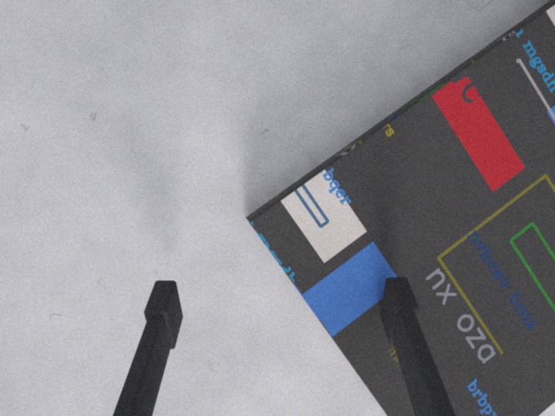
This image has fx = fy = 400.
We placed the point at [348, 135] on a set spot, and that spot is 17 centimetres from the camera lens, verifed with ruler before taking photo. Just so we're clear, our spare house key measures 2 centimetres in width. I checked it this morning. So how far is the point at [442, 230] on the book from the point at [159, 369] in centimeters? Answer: Straight line: 11 centimetres.
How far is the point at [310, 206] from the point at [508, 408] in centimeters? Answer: I get 11 centimetres.
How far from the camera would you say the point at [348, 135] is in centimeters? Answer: The stated value is 17 centimetres.
